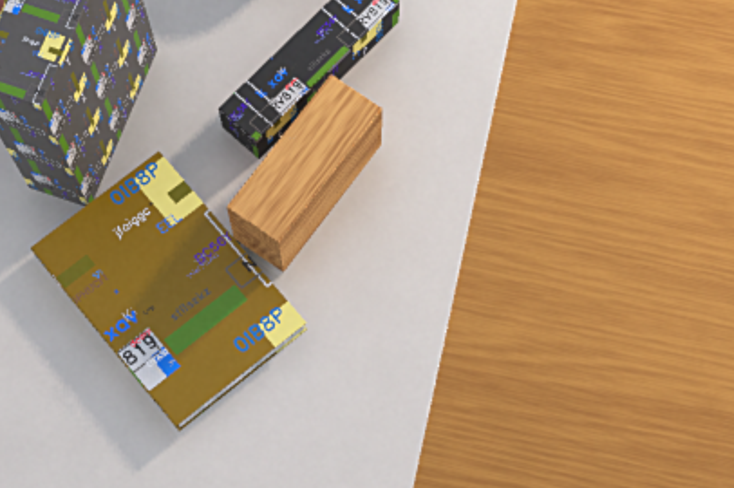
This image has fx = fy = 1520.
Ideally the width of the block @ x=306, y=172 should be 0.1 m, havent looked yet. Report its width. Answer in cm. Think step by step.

Depth ≈ 126.7 cm
Opposite edges: (273, 146), (339, 197)
Span in the image = √((339 - 273)² + (197 - 146)²) = 83 px
Actual span = depth · span in the image / focal length = 126.7 · 83 / 1520 = 6.9 cm
